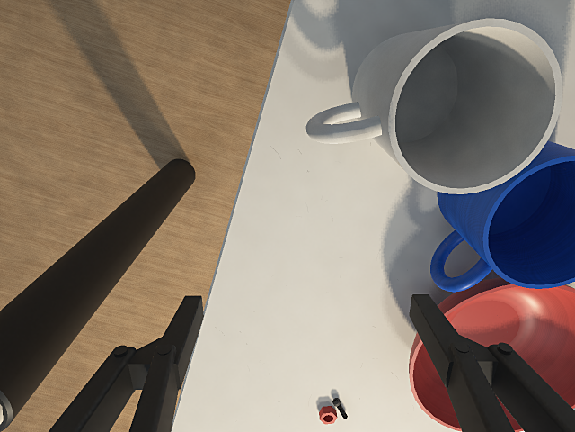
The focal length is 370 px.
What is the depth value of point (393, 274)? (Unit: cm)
~32.6 centimetres
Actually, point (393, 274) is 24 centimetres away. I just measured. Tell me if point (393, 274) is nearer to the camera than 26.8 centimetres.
yes
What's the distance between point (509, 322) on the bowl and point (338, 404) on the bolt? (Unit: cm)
~13.4 centimetres
